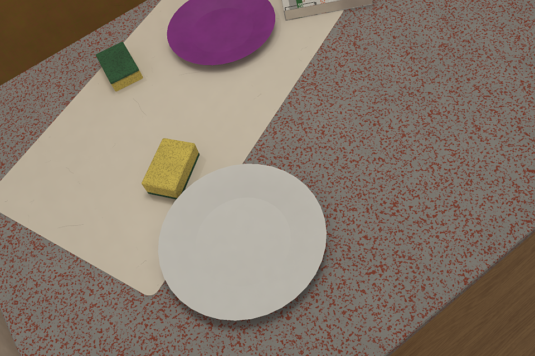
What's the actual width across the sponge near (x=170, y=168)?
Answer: Just about 7 centimetres.
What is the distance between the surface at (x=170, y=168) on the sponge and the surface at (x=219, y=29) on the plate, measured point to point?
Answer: 36.9 centimetres or so.
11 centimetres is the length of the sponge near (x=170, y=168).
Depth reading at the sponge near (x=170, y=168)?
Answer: Depth: 92.1 centimetres.
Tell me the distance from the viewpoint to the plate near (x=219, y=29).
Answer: 114 centimetres.
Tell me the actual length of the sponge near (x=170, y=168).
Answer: 11 centimetres.
